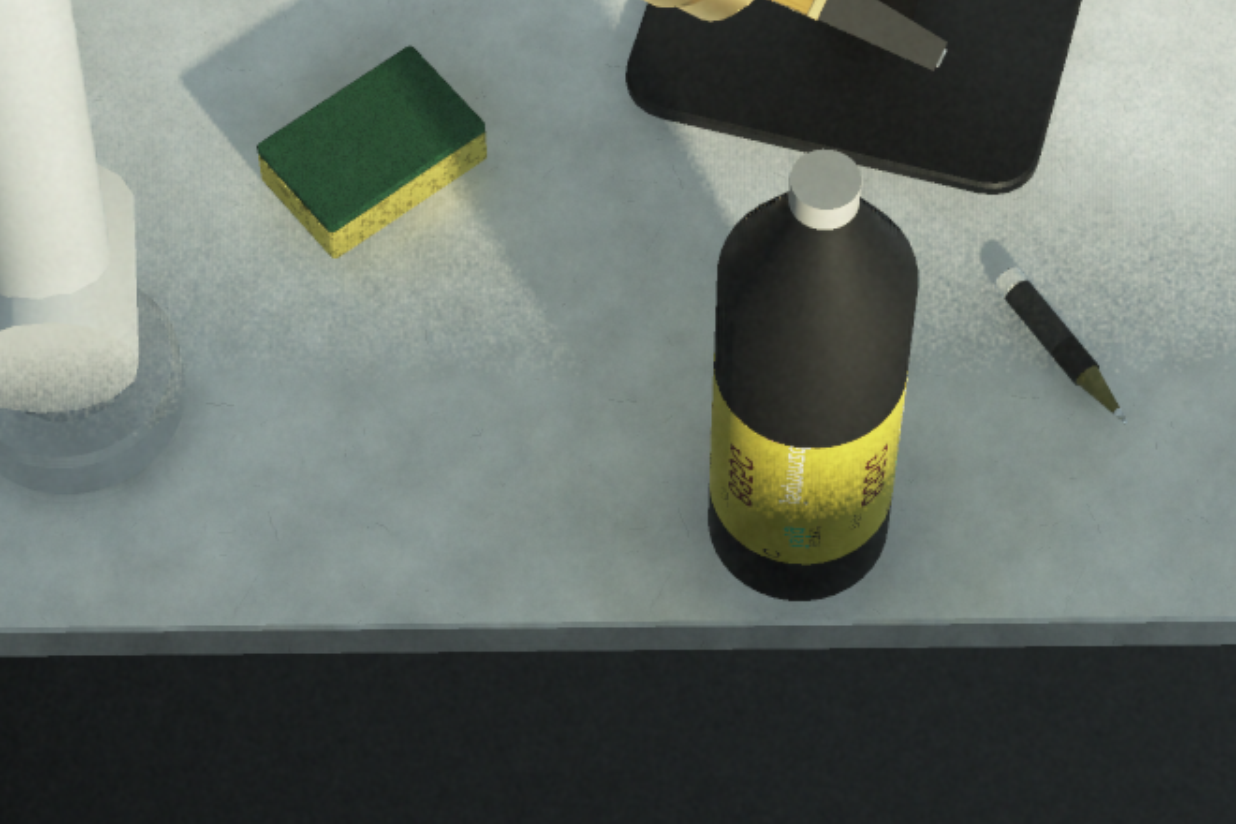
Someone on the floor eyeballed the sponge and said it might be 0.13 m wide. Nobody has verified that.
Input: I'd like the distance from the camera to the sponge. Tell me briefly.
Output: The sponge sits about 1.93 m away.
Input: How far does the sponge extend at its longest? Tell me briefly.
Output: Around 0.11 m long.
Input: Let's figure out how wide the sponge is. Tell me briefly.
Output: I'd put it at 0.07 m.
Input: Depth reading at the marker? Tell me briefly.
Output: 1.89 m.
